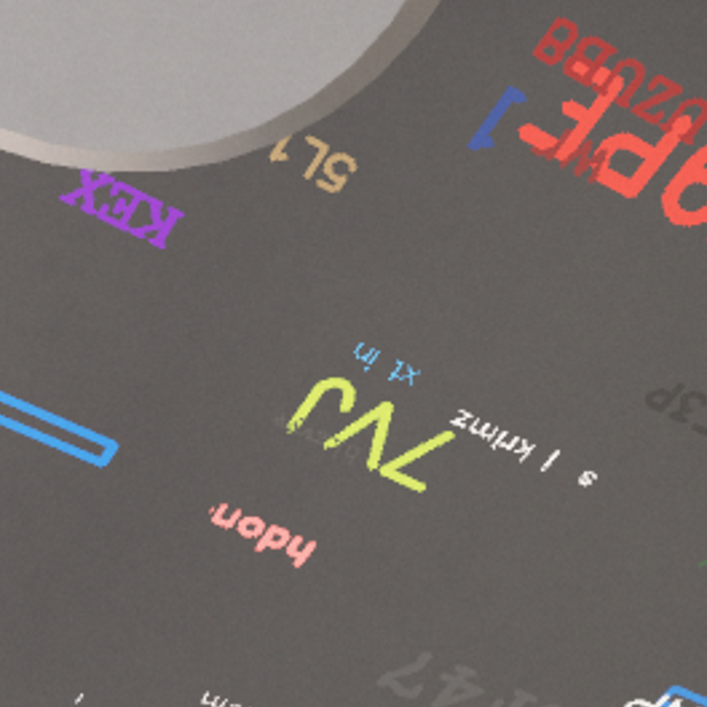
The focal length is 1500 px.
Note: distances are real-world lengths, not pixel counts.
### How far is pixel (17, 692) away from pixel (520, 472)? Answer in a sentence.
Measured in 3D, the distance from pixel (17, 692) to pixel (520, 472) is 12.8 cm.

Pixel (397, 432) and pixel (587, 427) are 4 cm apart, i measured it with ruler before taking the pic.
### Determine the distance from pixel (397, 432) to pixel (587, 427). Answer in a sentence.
Pixel (397, 432) and pixel (587, 427) are 4 cm apart.

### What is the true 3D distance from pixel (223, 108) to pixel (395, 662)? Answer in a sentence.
The straight-line distance between pixel (223, 108) and pixel (395, 662) is 23.2 cm.

